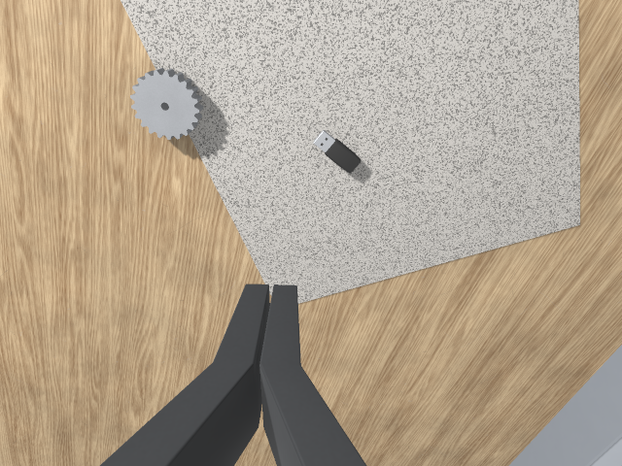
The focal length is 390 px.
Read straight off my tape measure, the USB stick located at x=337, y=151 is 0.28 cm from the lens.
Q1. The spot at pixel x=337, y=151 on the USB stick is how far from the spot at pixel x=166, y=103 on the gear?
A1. 13 cm

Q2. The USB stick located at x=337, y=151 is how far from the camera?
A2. I think there's been a mix-up: it looks like 29.1 cm, not 0.28 cm.

